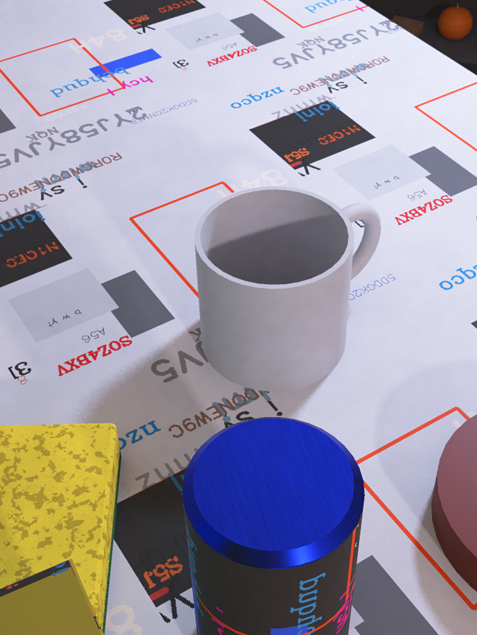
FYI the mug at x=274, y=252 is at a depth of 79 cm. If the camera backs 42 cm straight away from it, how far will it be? 121 cm
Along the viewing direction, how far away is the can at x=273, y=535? 45.7 cm
